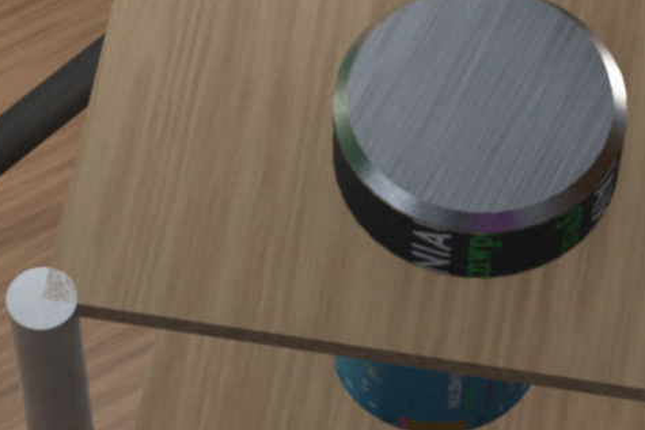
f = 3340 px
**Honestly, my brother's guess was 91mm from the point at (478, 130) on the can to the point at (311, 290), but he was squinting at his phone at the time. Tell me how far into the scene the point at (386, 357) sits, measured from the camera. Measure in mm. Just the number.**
967

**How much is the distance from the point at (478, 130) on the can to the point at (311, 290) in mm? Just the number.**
68

